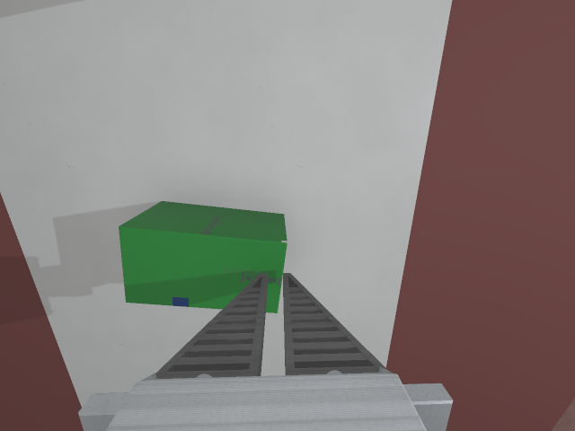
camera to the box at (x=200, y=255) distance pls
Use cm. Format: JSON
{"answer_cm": 14.4}
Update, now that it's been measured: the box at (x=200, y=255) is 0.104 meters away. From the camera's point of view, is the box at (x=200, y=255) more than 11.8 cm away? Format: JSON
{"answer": false}
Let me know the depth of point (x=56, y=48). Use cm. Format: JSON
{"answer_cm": 11.2}
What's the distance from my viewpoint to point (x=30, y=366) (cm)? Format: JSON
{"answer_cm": 17.1}
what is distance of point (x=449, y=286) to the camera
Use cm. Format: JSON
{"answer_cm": 16.6}
